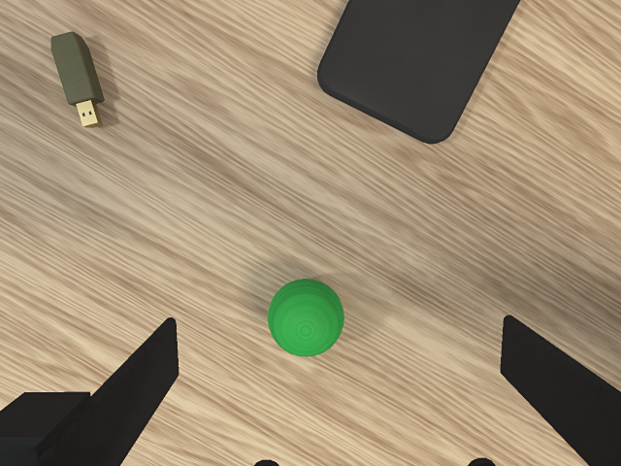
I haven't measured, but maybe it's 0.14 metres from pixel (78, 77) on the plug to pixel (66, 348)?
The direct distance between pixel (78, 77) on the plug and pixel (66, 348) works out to 0.15 metres.
